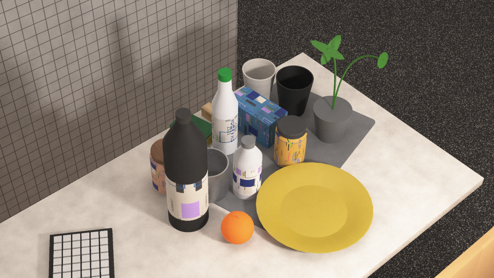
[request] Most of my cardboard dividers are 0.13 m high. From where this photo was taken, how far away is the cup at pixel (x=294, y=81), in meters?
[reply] Estimated at 1.87 m.
